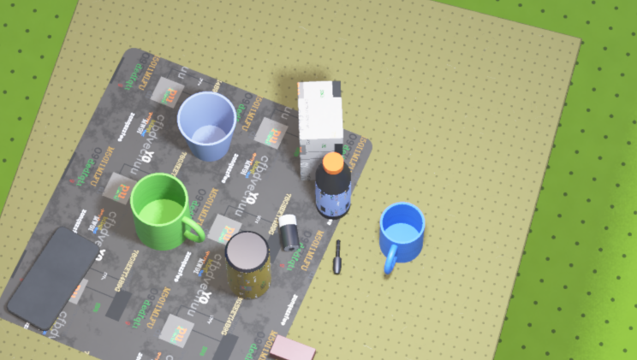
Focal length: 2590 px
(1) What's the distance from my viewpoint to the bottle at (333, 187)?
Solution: Approx. 3.83 m.
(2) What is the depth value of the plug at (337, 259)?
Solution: Approx. 3.9 m.
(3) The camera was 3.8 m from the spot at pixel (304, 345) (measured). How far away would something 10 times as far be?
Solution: 38 m.
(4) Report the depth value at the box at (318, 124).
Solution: Approx. 3.78 m.
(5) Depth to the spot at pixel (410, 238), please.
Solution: Approx. 3.88 m.
